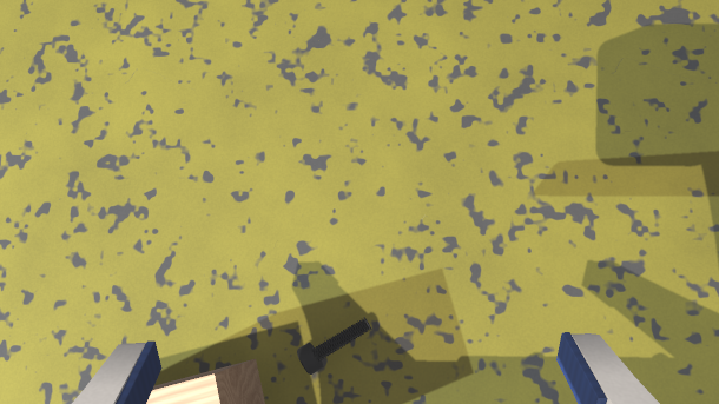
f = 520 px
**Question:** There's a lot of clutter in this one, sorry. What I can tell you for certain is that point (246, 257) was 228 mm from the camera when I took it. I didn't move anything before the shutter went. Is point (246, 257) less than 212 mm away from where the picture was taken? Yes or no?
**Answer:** no

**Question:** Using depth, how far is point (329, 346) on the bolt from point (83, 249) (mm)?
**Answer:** 122 mm

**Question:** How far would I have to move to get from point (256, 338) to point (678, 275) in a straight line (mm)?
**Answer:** 177 mm

